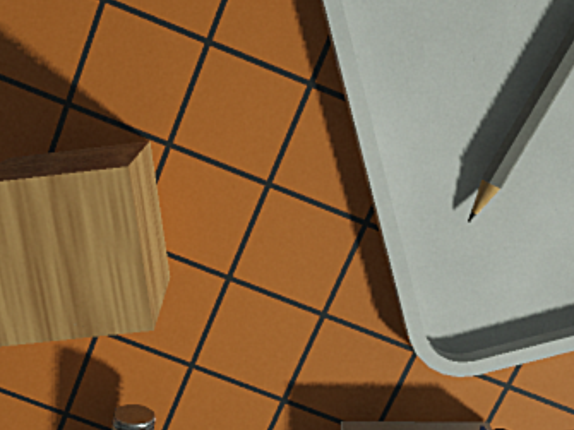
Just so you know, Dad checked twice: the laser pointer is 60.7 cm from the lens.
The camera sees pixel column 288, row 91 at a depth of 26.6 cm.
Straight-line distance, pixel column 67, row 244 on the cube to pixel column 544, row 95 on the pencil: 16.2 cm.
